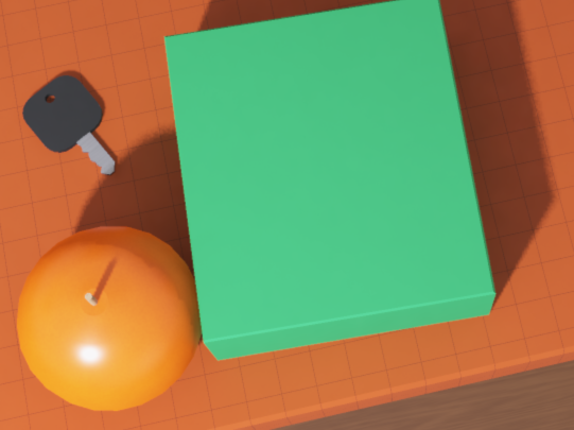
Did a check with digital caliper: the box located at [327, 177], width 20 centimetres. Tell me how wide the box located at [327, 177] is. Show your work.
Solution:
Actual span = 20.0 cm (your figure)
So the width is 20.0 cm.
